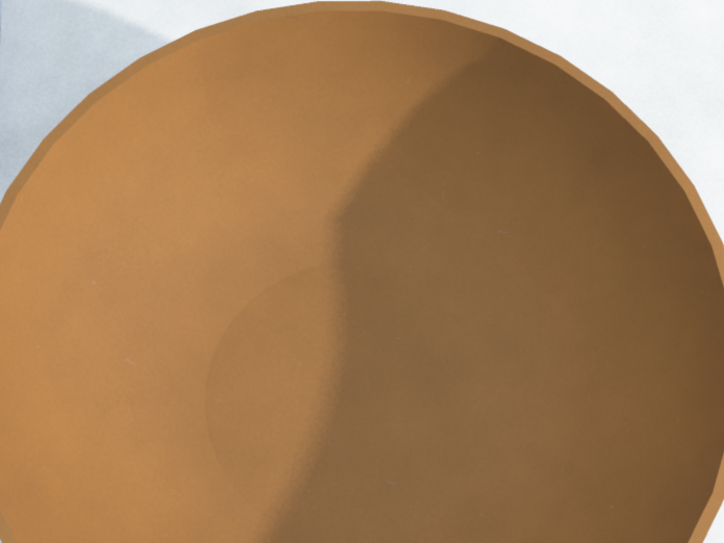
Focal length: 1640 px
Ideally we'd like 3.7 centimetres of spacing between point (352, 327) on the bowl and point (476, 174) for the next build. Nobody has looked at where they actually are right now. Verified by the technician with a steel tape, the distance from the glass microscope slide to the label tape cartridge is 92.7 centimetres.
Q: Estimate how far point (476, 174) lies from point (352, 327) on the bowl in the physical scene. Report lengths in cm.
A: About 5.3 cm.
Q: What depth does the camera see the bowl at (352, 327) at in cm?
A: About 43.8 cm.
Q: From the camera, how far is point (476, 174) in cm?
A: About 44.2 cm.
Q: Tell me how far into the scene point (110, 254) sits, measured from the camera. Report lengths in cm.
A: About 42.8 cm.
